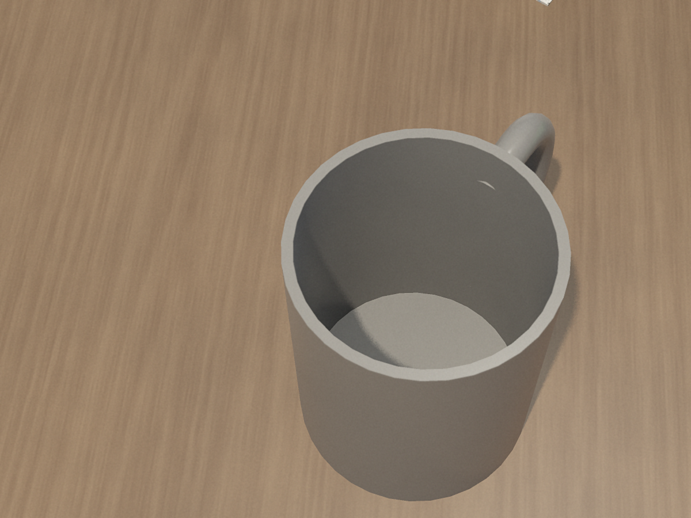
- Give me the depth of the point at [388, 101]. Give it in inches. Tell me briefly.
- About 17.2 in from the camera.
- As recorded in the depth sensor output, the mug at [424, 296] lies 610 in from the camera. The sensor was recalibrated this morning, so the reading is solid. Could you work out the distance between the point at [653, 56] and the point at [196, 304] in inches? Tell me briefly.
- About 7.6 in apart.
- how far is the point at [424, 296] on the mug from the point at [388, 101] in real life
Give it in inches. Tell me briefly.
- ~3.3 in
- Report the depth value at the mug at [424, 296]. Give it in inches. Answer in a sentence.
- Roughly 15.5 in. The 610 in figure must have the wrong number or unit.
